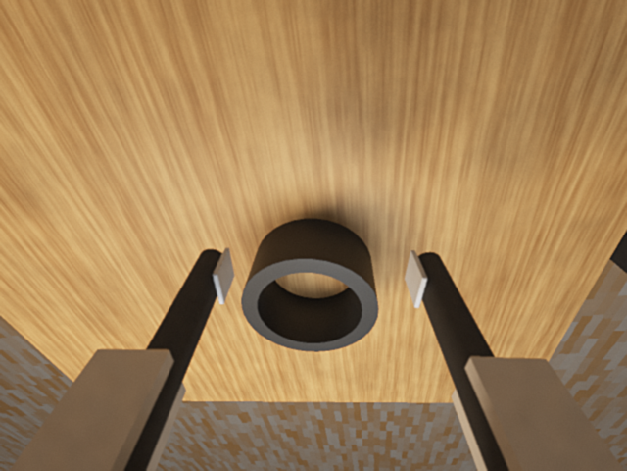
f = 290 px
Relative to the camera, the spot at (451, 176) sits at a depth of 0.197 meters.
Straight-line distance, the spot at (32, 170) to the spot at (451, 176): 0.297 meters.
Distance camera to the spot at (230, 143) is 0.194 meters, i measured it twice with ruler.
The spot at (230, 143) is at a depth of 0.194 meters.
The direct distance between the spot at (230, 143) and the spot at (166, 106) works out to 0.043 meters.
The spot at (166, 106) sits 0.183 meters from the camera.
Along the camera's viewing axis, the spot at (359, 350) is 0.317 meters out.
